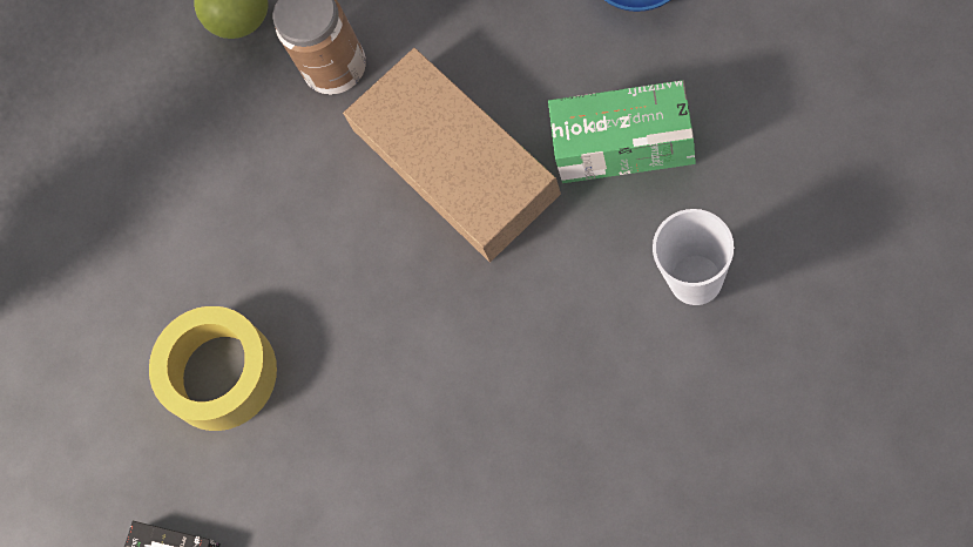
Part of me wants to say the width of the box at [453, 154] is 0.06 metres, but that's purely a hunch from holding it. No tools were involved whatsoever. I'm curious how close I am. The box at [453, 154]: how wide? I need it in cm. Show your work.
Depth: about 155.4 cm
Edges: (415, 190), (487, 116)
Size in the image = sqrt((487 - 415)^2 + (190 - 116)^2) = 103 px
Focal length: about 1580 px
Real size = depth * size in the image / focal length = 155.4 * 103 / 1580 = 10.1 cm
